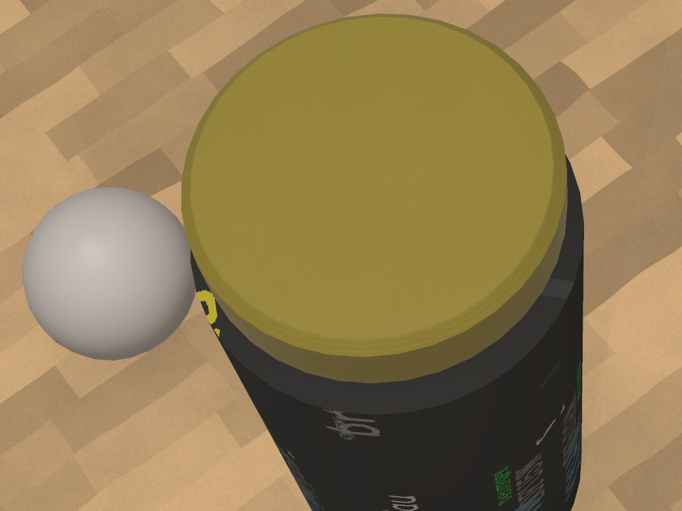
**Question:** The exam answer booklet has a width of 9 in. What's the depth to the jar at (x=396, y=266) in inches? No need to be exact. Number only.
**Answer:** 9

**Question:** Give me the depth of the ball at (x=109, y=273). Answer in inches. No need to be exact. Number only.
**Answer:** 14

